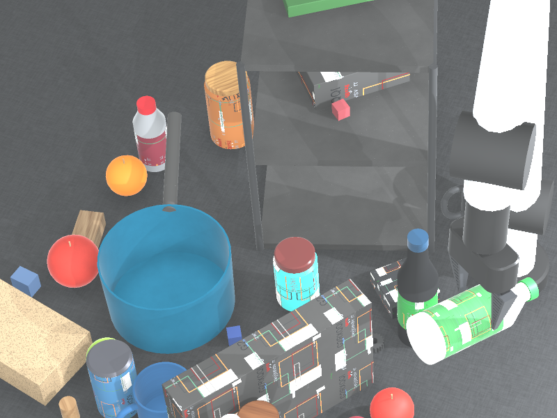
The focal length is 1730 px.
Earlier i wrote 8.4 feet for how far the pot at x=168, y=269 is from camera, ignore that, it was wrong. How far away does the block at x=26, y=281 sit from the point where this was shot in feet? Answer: About 8.8 feet.
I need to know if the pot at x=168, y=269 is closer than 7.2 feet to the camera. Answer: No.
